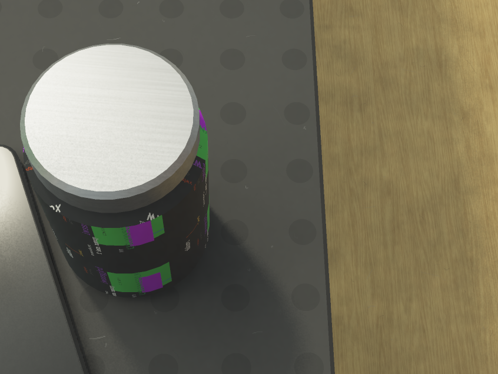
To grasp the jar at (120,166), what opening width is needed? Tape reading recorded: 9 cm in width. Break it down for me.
Actual span ≈ 9.0 cm (as stated)
There's nothing to calculate: the width is 9.0 cm.
